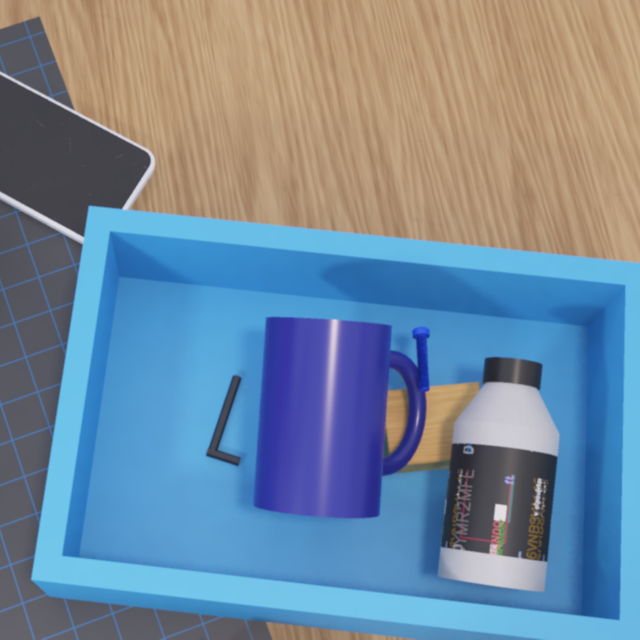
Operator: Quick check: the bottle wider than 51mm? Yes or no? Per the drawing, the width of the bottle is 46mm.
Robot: No
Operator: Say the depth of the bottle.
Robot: 575mm
